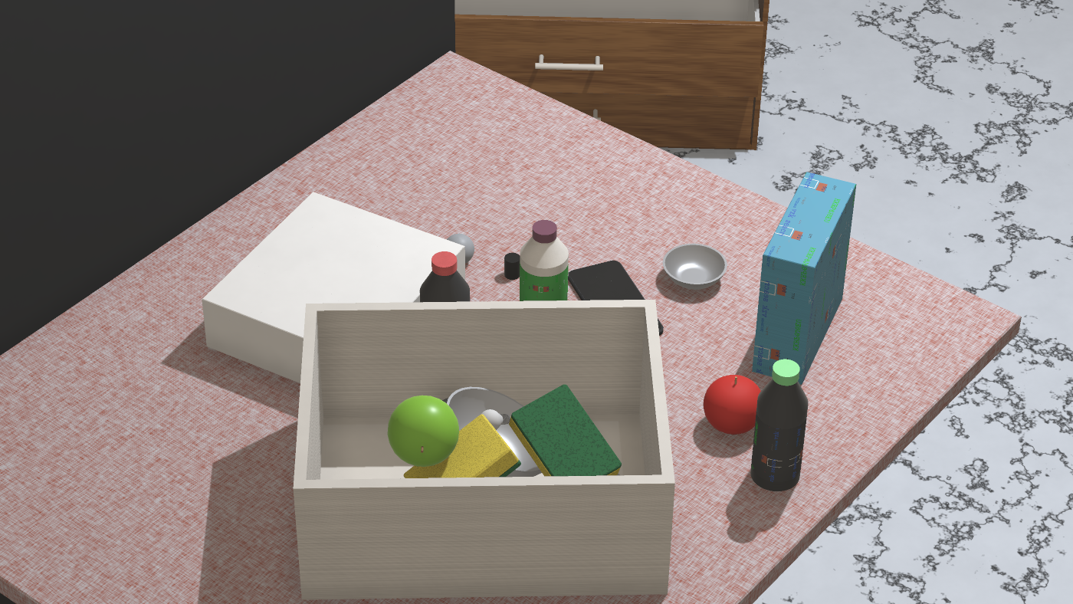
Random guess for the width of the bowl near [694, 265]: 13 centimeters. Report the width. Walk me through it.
Distance ≈ 301.2 cm
Edge pixels: (664, 266), (726, 266)
Size in the image = 726 - 664 = 62 px
Focal length ≈ 2370 px
Physical size = distance · size in the image / focal length = 301.2 · 62 / 2370 = 7.9 cm
